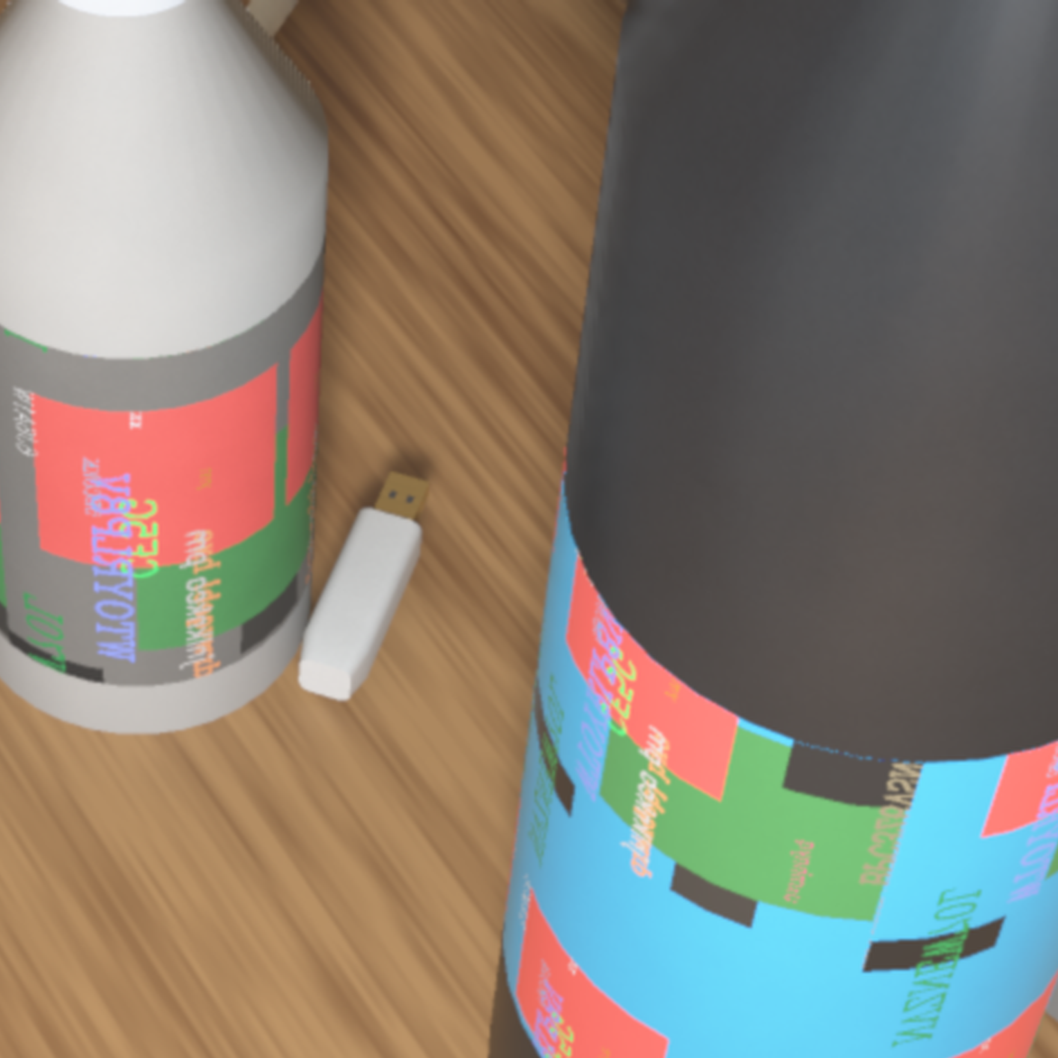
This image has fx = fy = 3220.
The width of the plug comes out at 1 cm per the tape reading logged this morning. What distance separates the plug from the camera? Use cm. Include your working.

Actual size ≈ 1.0 cm (from the question)
Endpoints: (333, 570), (399, 599)
Apparent size = √((399 - 333)² + (599 - 570)²) = 72 px
Distance from the camera = focal length · actual size / apparent size = 3220 · 1.0 / 72 = 44.7 cm
